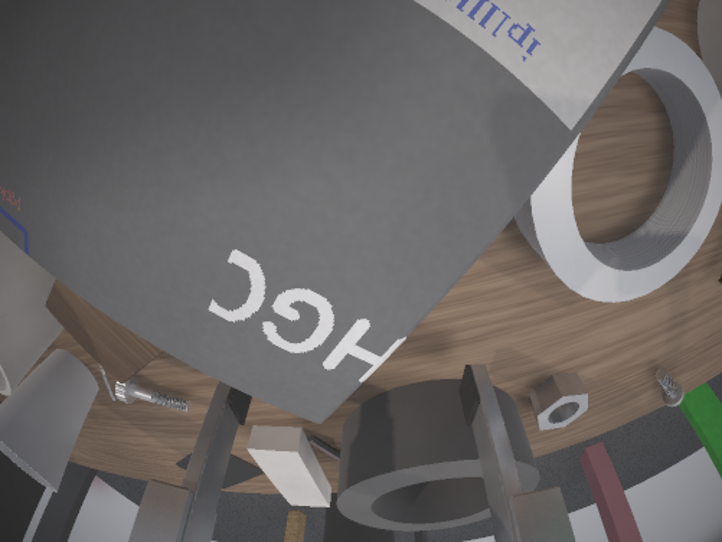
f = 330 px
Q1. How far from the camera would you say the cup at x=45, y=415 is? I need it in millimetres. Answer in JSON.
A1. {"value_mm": 129}

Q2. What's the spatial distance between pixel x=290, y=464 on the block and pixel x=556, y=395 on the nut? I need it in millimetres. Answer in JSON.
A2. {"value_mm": 164}

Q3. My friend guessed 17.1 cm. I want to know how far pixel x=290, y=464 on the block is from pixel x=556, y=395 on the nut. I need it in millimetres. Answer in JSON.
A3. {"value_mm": 164}

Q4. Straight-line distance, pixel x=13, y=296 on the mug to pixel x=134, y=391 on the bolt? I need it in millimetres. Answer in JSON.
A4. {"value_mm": 110}

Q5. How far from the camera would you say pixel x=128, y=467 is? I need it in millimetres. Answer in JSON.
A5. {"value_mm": 273}

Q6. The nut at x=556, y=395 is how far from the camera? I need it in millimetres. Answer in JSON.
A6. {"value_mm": 149}

